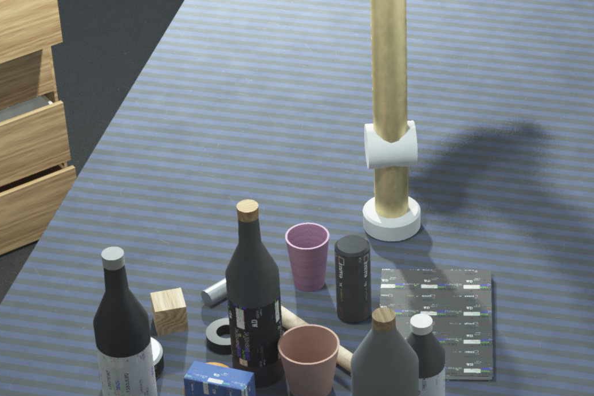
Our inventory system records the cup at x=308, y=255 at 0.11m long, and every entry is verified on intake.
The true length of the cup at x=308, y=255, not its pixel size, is 0.11m.
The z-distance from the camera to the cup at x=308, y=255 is 3m.
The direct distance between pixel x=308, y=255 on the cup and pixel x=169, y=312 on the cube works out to 0.24m.
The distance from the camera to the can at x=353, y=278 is 2.94m.
